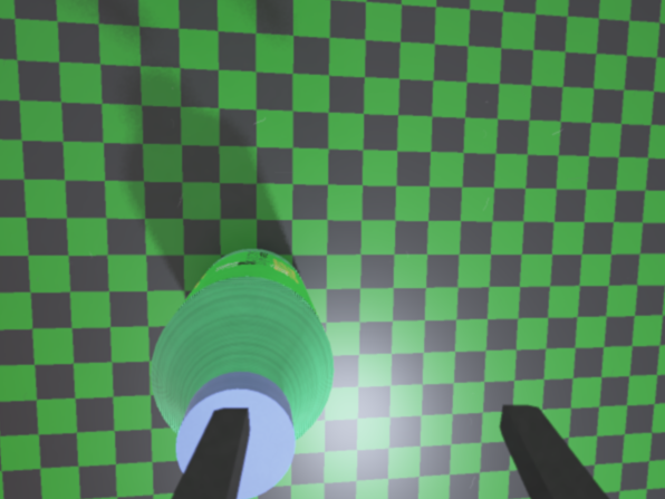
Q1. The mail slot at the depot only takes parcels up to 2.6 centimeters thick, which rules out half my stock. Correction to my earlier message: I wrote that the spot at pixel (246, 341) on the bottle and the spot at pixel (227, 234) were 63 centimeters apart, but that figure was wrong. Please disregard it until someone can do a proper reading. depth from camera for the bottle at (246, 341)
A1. Roughly 15.3 centimeters.

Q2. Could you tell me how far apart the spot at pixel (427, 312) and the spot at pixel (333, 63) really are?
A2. The distance is about 16.2 centimeters.

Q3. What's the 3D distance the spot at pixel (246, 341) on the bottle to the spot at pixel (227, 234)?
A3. About 14.8 centimeters, straight-line.

